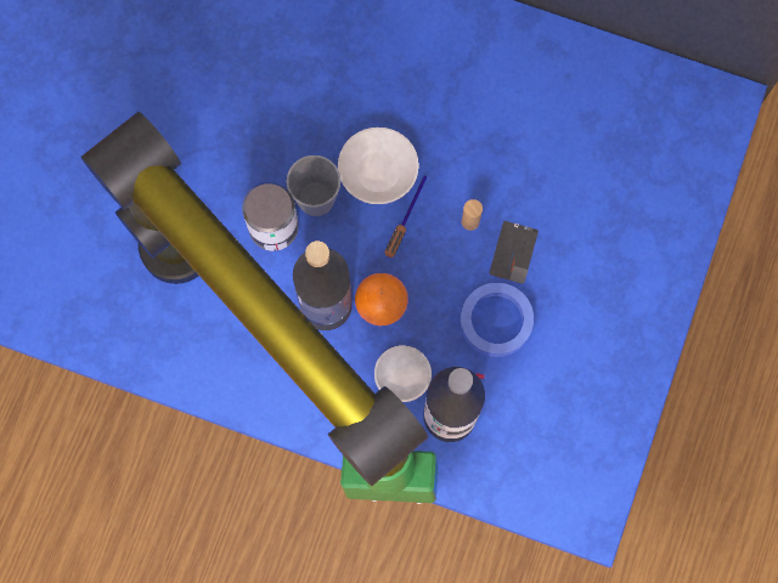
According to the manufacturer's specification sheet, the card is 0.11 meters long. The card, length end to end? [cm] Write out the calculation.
Physical span ≈ 11.0 cm (as stated)
Answer: 11.0 cm
